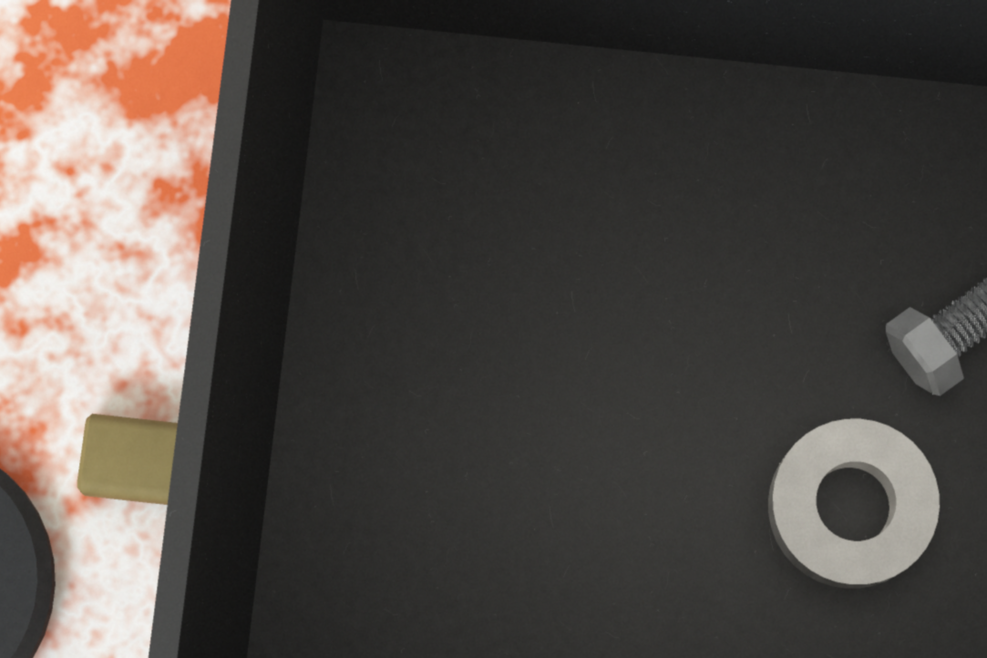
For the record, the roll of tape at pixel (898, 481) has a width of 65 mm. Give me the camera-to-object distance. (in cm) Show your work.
Actual span ≈ 6.5 cm (from the question)
Edge pixels: (789, 452), (918, 556)
Apparent span = √((918 - 789)² + (556 - 452)²) = 166 px
Focal length ≈ 2630 px
Distance from the camera = focal length · actual span / apparent span = 2630 · 6.5 / 166 = 103.0 cm
